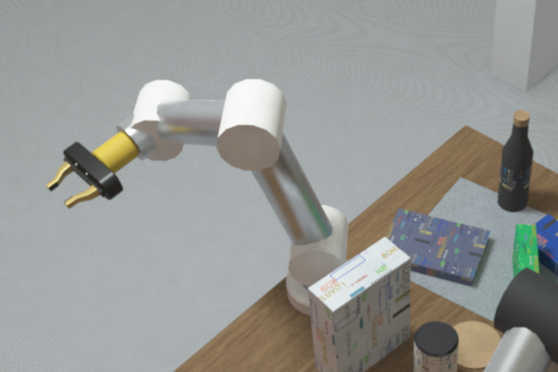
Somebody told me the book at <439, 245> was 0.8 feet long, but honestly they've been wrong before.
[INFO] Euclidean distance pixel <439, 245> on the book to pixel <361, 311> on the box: 1.1 feet
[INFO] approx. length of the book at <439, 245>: 0.6 feet
